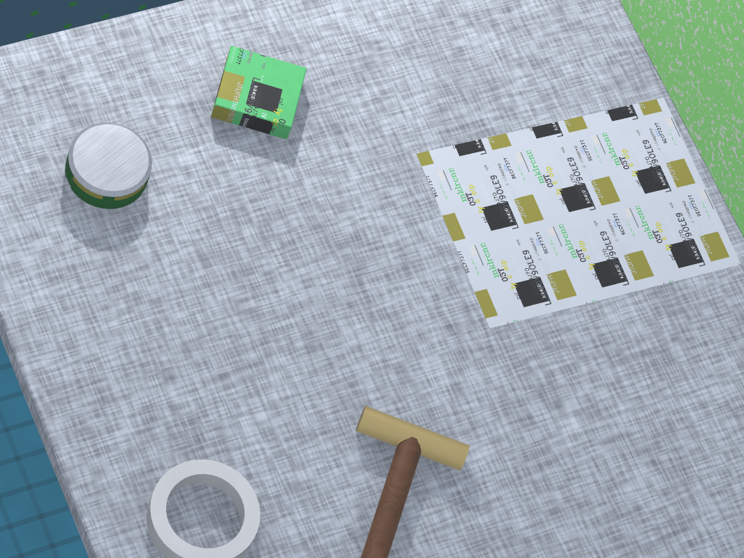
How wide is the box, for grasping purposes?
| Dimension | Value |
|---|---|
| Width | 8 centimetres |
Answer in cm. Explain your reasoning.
Actual size = 8.0 cm, as given
Answer: 8.0 cm
